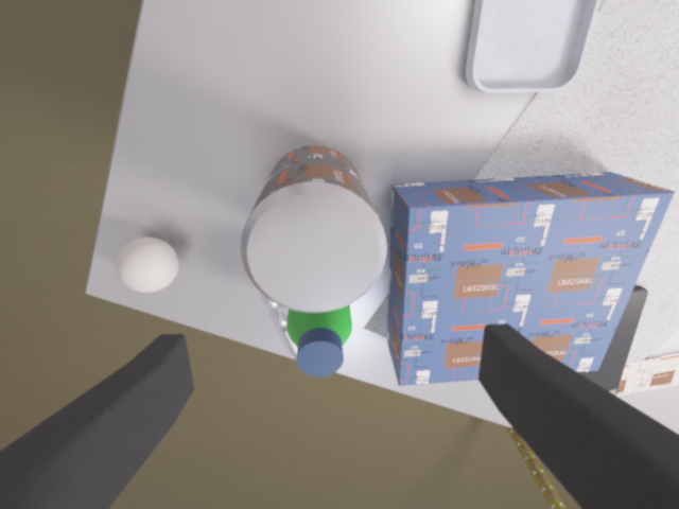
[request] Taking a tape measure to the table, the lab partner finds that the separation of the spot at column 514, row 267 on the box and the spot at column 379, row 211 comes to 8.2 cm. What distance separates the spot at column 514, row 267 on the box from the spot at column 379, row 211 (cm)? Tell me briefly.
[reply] Using the given value, 8.2cm.
